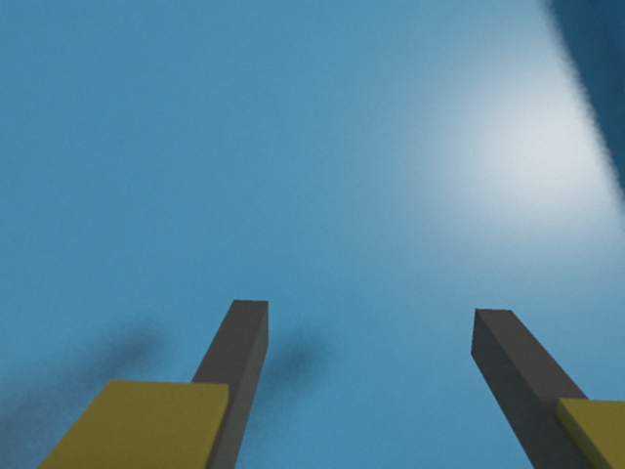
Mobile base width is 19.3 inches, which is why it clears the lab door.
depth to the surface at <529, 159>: 7.3 inches
